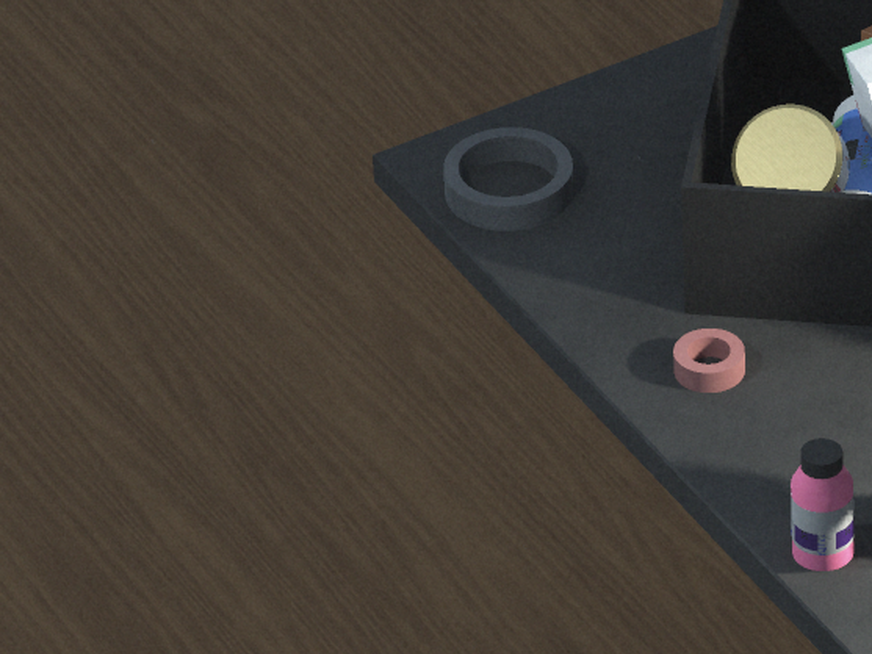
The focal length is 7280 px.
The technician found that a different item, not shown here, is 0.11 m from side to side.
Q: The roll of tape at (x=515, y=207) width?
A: ~0.1 m
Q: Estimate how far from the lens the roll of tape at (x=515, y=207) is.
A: ~5.52 m
